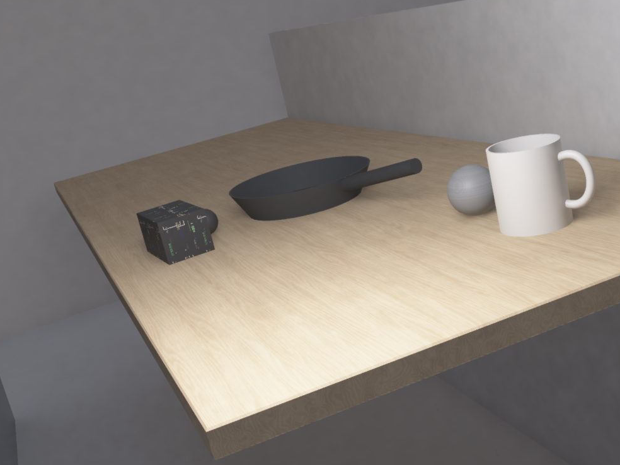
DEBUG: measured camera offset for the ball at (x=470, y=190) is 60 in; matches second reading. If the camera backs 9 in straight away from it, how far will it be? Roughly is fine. 69 in
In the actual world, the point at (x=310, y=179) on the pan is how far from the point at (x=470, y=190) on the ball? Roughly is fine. Around 27 in
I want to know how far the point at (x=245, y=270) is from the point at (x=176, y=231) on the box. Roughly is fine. Around 9 in
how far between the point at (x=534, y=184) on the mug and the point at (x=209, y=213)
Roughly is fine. Around 31 in
